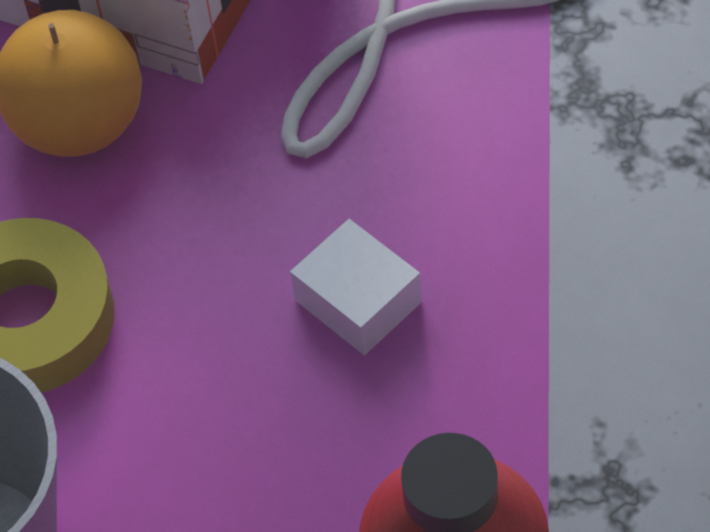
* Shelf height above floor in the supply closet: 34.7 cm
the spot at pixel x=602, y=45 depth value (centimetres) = 97.1
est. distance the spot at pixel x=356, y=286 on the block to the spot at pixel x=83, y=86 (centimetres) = 13.8
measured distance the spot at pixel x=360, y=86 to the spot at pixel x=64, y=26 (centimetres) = 12.6
